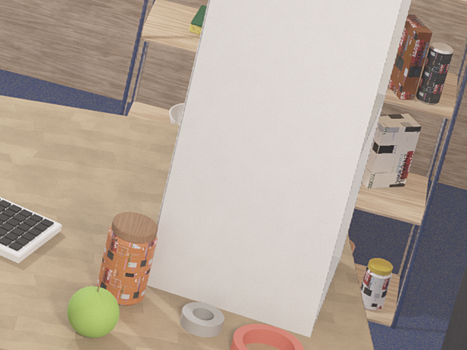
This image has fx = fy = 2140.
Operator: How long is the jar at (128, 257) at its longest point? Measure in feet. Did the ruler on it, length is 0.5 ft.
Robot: 0.5 ft
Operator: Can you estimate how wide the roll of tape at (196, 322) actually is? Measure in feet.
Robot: 0.2 ft
